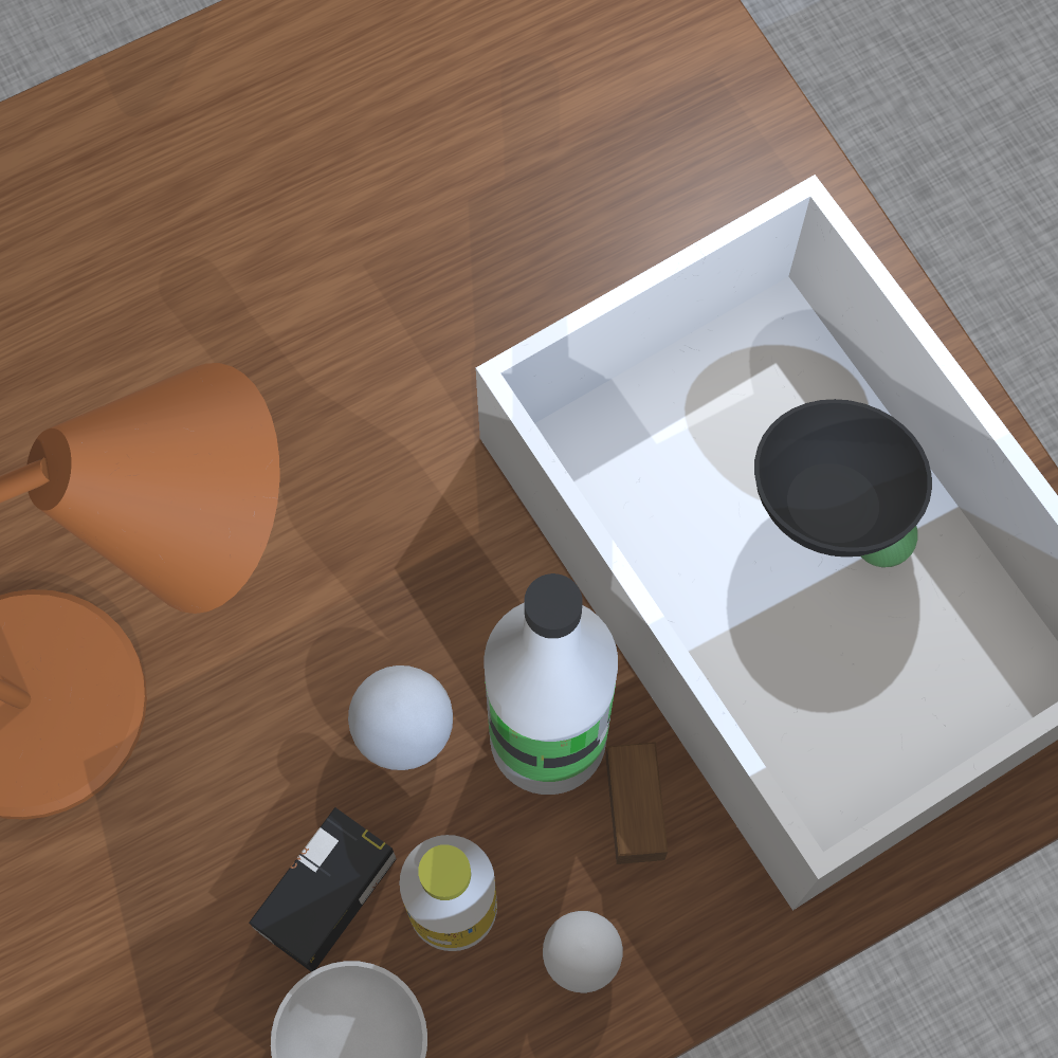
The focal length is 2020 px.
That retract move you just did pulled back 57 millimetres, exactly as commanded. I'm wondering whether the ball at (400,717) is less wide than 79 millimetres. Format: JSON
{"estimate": true}
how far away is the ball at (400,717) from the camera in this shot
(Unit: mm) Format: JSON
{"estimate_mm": 1254}
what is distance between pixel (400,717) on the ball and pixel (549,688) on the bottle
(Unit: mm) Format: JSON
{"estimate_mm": 179}
